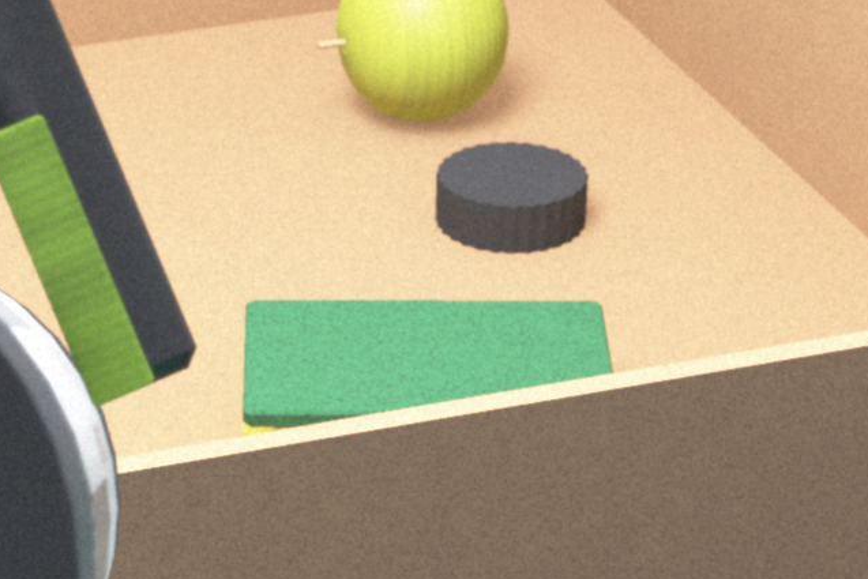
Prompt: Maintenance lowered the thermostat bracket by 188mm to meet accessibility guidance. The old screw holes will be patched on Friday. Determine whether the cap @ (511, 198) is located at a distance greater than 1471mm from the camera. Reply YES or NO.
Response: NO.

